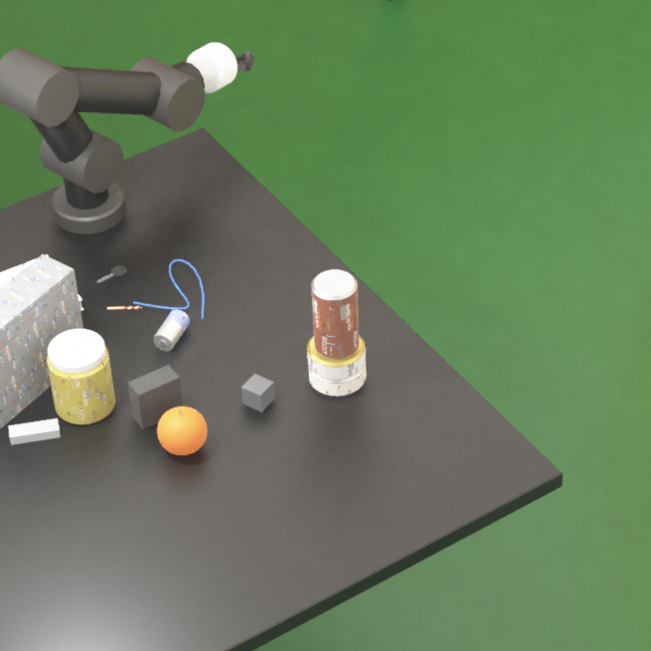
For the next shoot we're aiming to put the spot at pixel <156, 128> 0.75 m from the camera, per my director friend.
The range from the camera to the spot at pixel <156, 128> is 4.6 m.
